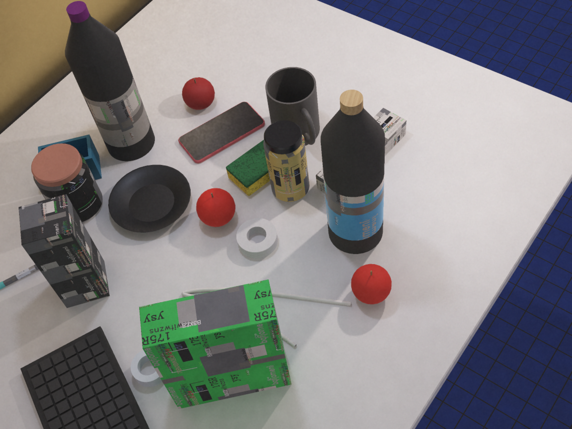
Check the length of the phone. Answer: 149 millimeters
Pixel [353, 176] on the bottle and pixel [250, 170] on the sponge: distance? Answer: 289 millimeters
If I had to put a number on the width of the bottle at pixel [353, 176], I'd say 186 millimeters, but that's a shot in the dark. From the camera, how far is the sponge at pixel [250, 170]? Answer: 1269 millimeters
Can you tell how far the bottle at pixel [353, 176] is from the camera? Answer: 1025 millimeters
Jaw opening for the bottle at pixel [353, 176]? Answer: 84 millimeters
